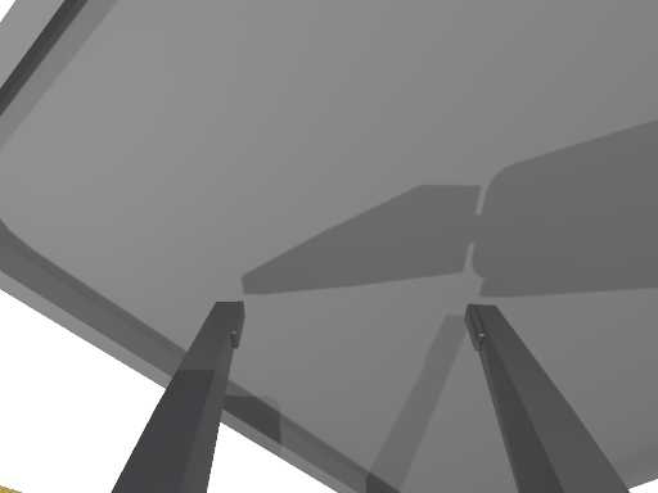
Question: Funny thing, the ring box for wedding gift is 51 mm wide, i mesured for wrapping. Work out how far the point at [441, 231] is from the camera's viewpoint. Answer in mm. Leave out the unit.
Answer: 152

